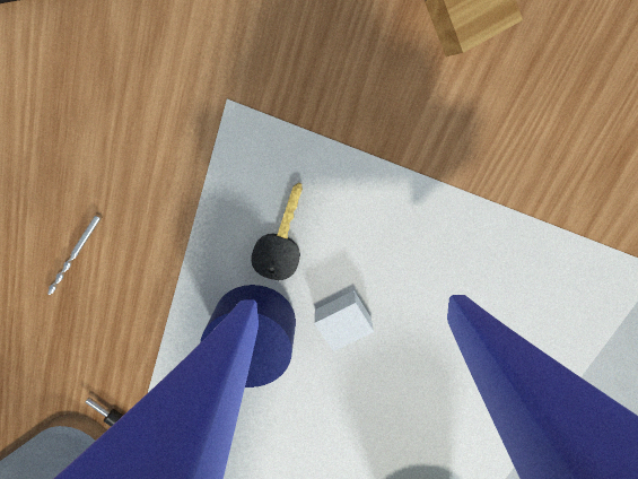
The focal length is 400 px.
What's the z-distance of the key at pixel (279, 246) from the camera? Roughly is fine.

Estimated at 23 centimetres.

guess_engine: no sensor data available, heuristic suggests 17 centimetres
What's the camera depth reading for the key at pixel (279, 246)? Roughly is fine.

About 23 centimetres from the camera.

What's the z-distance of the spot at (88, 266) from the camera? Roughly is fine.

About 24 centimetres.

